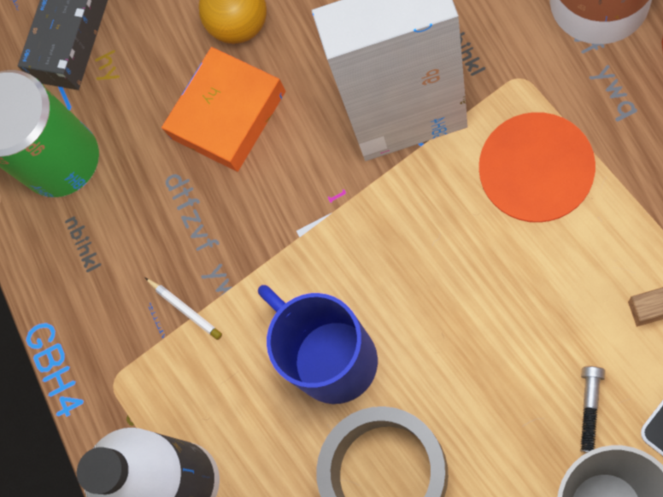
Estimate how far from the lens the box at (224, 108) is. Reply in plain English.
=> The box at (224, 108) is at a depth of 34.3 inches.
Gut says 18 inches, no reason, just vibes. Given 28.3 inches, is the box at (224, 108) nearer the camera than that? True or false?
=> False.
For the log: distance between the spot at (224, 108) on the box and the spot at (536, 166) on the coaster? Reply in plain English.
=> The straight-line distance between the spot at (224, 108) on the box and the spot at (536, 166) on the coaster is 10.8 inches.
